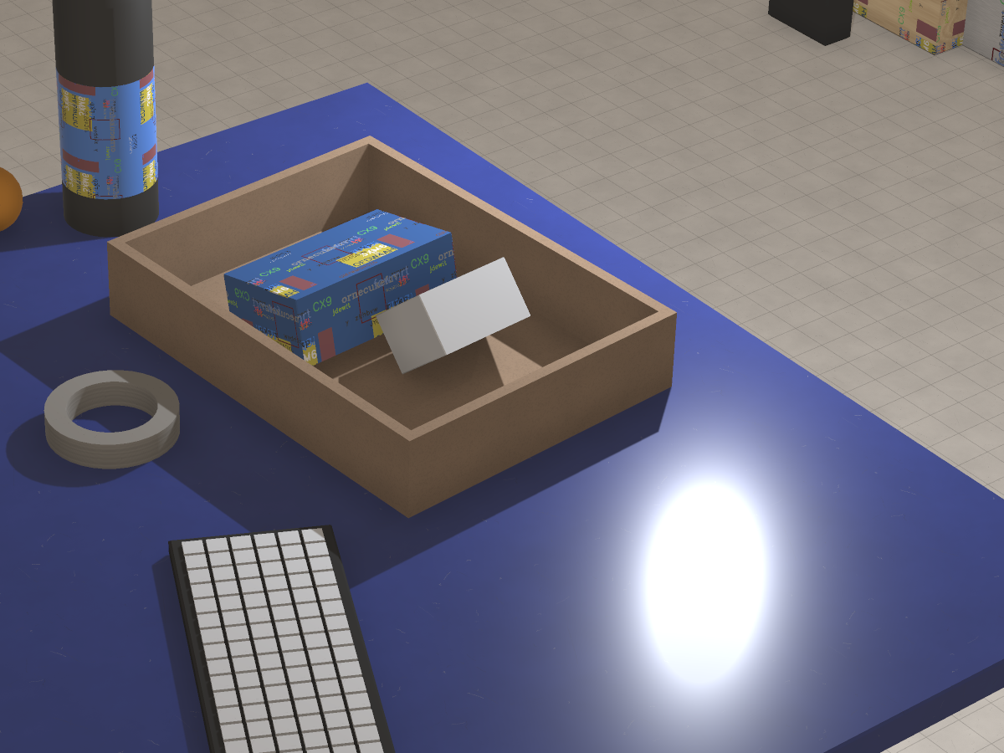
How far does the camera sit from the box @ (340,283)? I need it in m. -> About 2.68 meters.
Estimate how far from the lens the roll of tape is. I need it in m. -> About 2.57 meters.
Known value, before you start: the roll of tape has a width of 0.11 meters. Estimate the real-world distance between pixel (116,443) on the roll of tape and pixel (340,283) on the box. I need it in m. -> About 0.24 meters.
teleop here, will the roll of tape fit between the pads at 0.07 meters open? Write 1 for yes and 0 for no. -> 0
